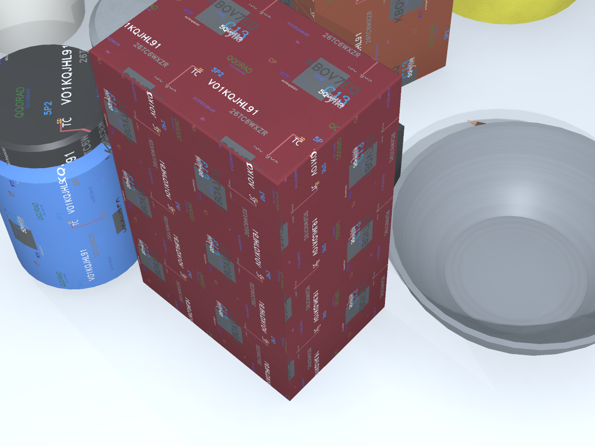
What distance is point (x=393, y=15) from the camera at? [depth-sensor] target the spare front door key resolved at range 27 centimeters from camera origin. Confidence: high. 59.7 centimeters
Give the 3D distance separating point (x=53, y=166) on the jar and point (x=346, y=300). 14.1 centimeters
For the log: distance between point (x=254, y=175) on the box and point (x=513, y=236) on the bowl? 21.3 centimeters
